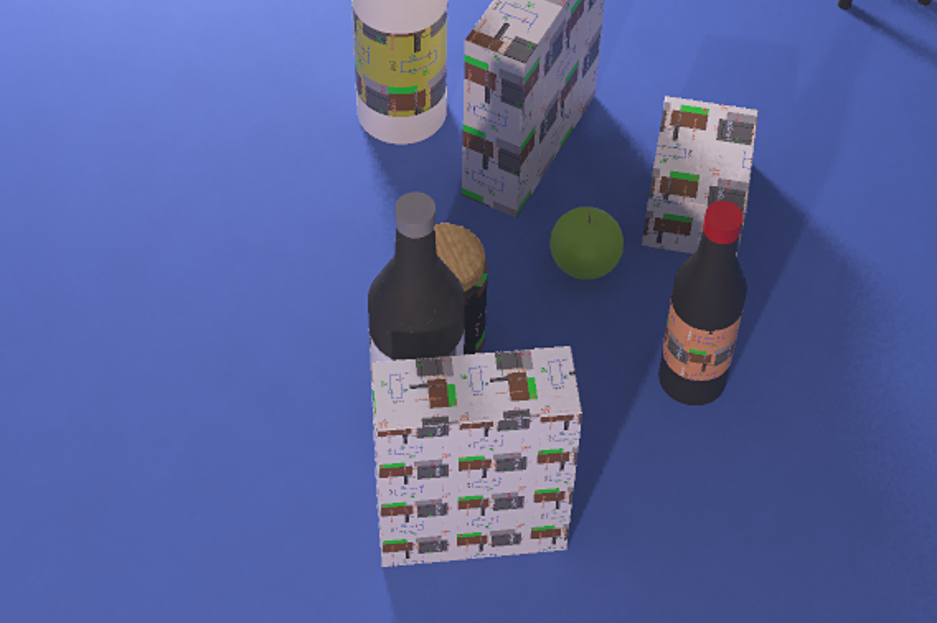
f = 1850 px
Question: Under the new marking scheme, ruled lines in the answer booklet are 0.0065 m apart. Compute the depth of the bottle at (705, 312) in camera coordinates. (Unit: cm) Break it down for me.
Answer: Physical span ≈ 5.7 cm
Opposite edges: (671, 296), (741, 309)
Span in the image = sqrt((741 - 671)^2 + (309 - 296)^2) = 71 px
Depth = focal length * physical span / span in the image = 1850 * 5.7 / 71 = 148.5 cm
